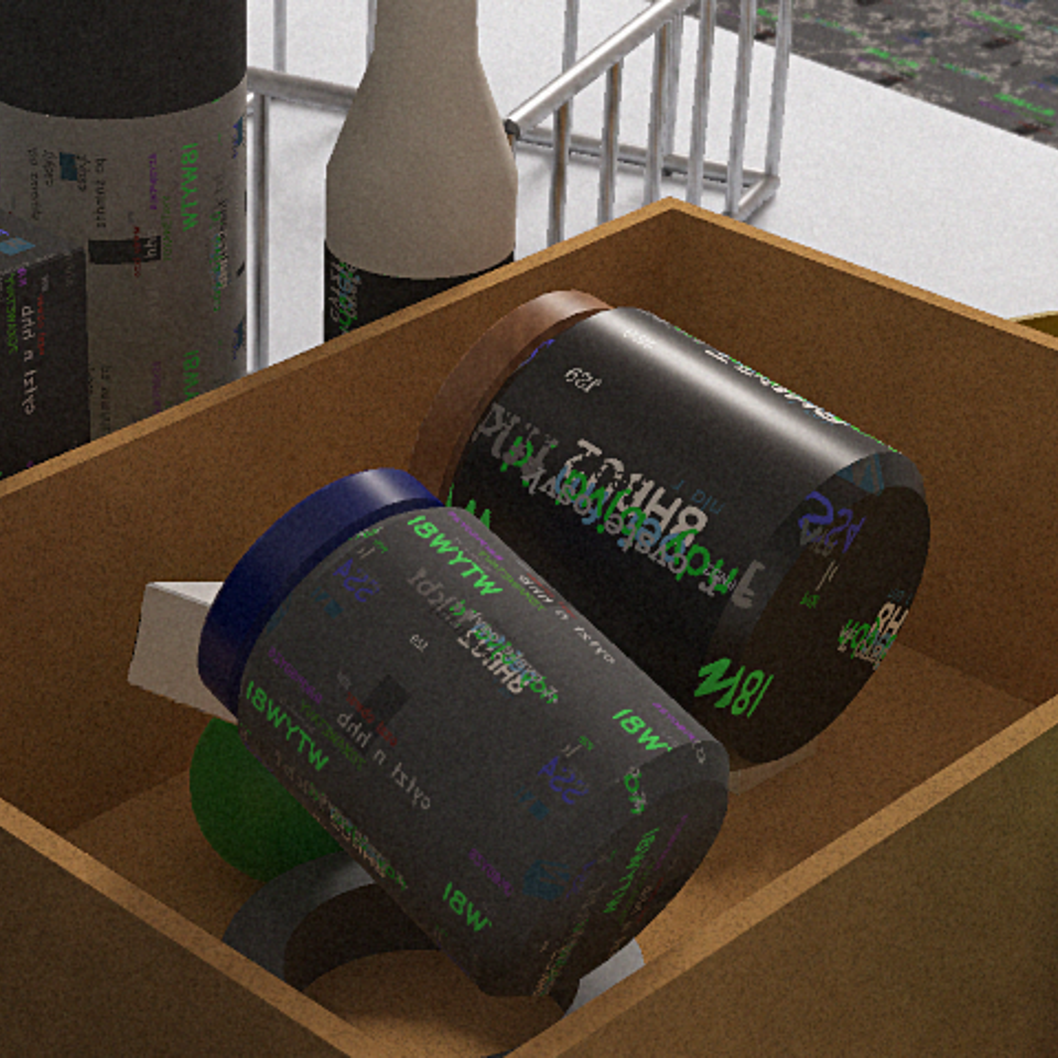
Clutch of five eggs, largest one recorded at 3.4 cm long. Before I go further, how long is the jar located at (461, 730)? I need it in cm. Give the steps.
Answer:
Distance from the camera ≈ 67.3 cm
Edge pixels: (265, 532), (652, 918)
Apparent span = √((652 - 265)² + (918 - 532)²) = 547 px
Focal length ≈ 3020 px
True span = distance from the camera · apparent span / focal length = 67.3 · 547 / 3020 = 12.2 cm
